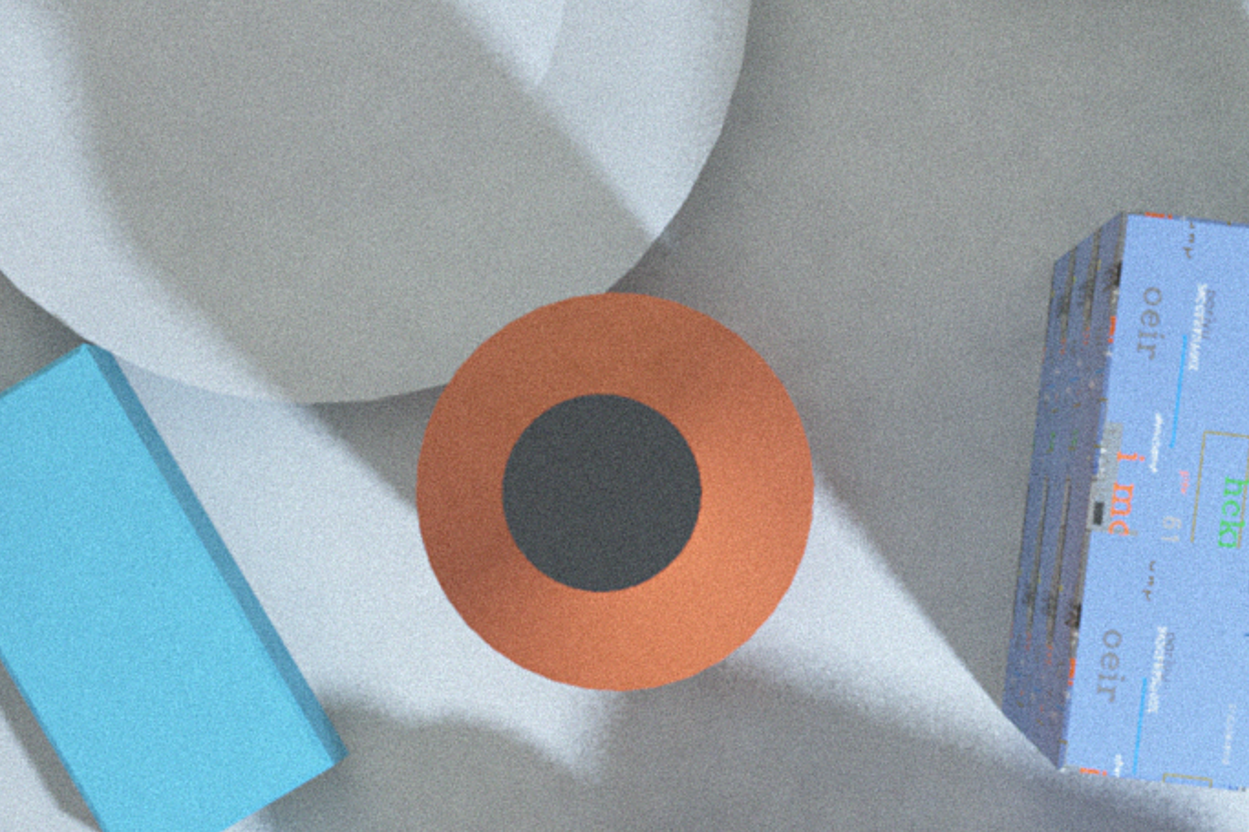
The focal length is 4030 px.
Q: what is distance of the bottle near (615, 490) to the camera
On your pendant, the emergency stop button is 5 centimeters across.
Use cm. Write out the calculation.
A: Physical size ≈ 6.5 cm
Endpoints: (437, 580), (792, 402)
Size in pixels = √((792 − 437)² + (580 − 402)²) = 397 px
Depth = focal length × physical size / size in pixels = 4030 × 6.5 / 397 = 66.0 cm
